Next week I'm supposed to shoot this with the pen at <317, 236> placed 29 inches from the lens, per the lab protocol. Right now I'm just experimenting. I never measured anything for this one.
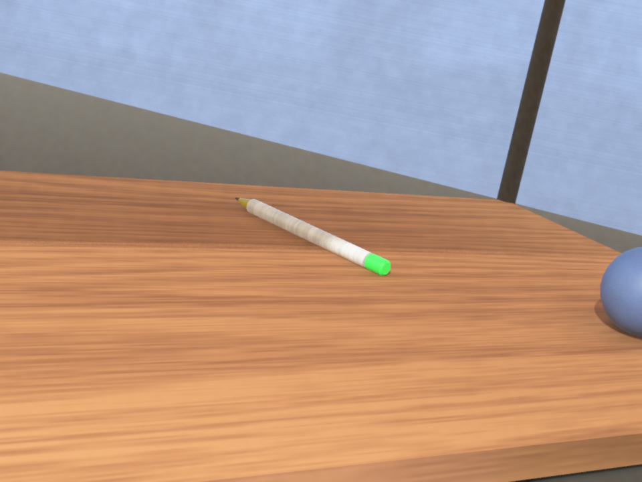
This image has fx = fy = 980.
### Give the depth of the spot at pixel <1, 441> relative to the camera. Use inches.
9.8 inches.

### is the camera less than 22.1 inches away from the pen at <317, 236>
Yes.

